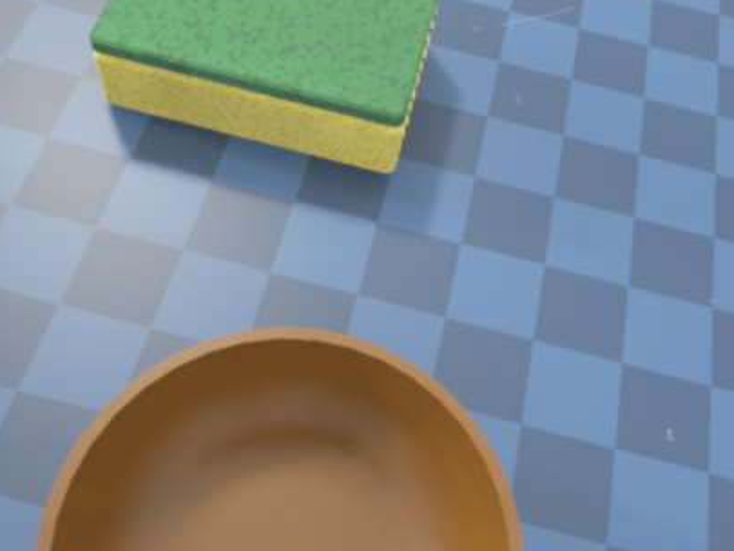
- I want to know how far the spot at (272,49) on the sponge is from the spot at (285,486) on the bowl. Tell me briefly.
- Estimated: 12.3 cm.
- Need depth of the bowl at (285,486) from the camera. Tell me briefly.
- 20 cm.
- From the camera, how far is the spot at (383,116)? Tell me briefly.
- The camera is 23.1 cm from the spot at (383,116).
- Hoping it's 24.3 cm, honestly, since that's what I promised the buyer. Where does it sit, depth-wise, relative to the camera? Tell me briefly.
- 23.1 cm, roughly.
